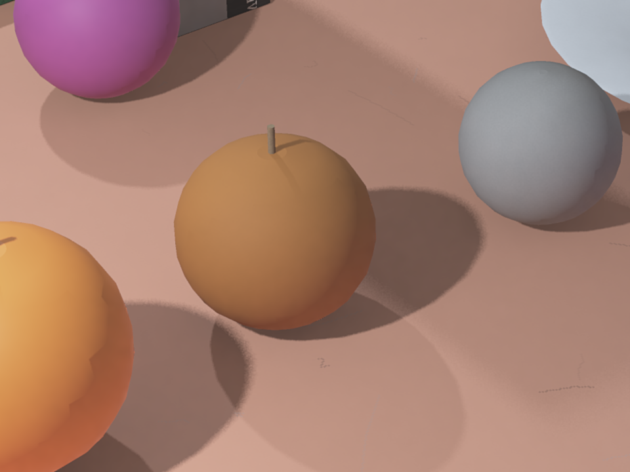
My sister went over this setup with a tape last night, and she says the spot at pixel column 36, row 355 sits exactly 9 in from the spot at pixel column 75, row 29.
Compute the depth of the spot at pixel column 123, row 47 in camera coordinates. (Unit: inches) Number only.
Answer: 32.9
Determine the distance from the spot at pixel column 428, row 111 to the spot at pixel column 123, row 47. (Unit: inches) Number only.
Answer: 4.9
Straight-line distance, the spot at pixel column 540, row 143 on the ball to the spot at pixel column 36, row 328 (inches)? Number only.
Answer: 8.2
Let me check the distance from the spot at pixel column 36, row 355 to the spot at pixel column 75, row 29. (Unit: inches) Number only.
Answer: 9
